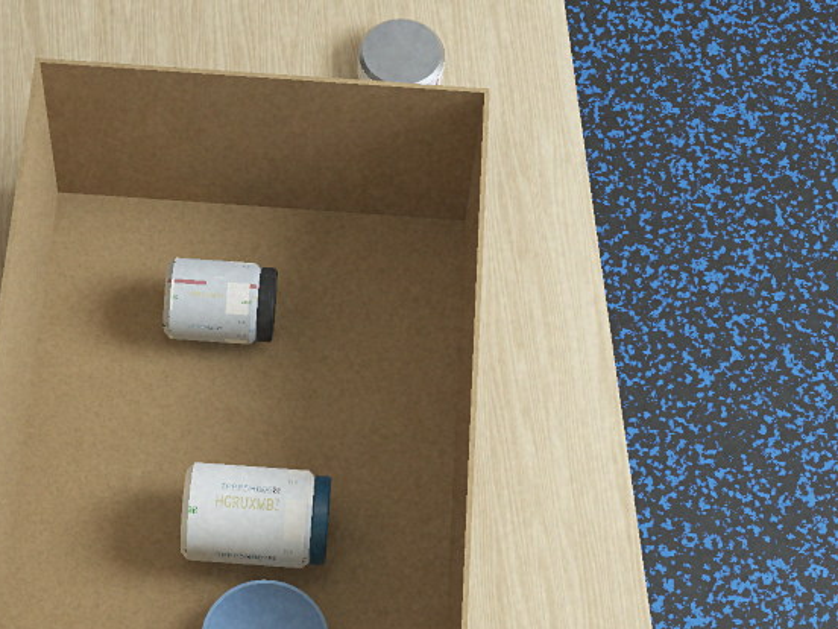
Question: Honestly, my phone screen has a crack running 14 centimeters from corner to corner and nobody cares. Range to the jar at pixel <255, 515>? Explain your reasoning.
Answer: Actual size ≈ 8.4 cm
Endpoints: (251, 564), (258, 467)
Size in the image = √((258 − 251)² + (564 − 467)²) = 97 px
Focal length ≈ 2390 px
Depth = focal length × actual size ÷ size in the image = 2390 × 8.4 ÷ 97 = 207.0 cm
